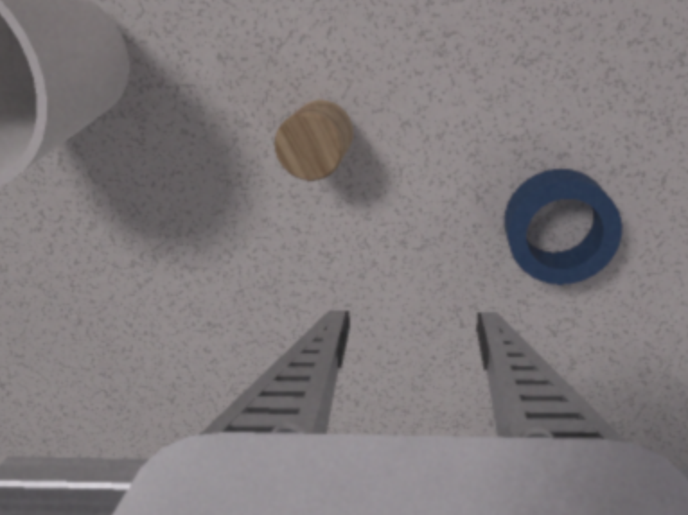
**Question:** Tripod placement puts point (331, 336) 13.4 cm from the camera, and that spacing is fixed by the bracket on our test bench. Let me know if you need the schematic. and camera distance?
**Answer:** 13.4 cm

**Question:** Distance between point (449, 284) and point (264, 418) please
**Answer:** Around 18.5 cm

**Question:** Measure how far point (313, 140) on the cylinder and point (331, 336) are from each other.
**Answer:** Around 11.1 cm

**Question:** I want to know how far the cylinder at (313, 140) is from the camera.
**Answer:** Around 22.6 cm

